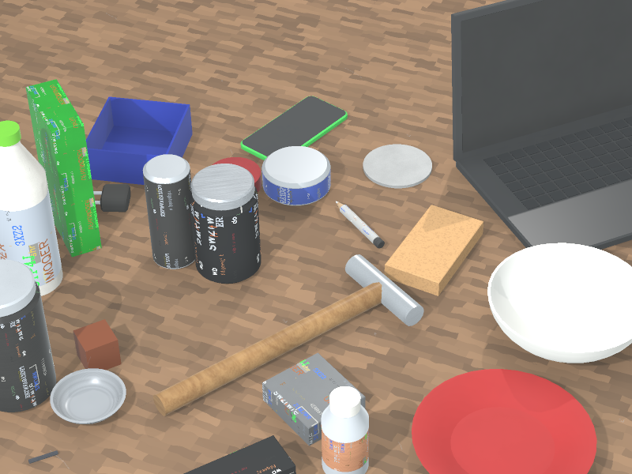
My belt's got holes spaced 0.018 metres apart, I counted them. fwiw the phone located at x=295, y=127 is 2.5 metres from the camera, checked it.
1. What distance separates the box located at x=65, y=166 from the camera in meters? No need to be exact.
2.1
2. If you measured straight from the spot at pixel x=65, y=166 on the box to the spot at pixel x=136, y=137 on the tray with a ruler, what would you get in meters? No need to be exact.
0.4
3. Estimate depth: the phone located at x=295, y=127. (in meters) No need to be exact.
2.5
